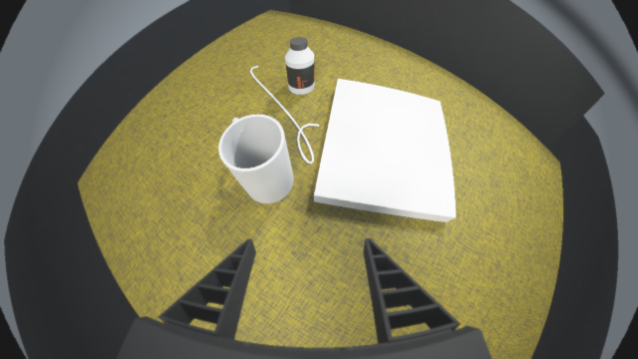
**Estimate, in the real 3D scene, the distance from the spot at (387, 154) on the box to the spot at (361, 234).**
Approximately 4.9 inches.

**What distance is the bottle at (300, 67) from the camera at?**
Approximately 13.2 inches.

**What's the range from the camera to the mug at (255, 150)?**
Approximately 11.8 inches.

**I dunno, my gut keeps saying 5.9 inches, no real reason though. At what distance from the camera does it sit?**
Approximately 11.8 inches.

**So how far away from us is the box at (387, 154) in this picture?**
Approximately 12.1 inches.

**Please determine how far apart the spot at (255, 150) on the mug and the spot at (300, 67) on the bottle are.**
Approximately 6.6 inches.

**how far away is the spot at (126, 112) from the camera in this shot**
Approximately 52 inches.

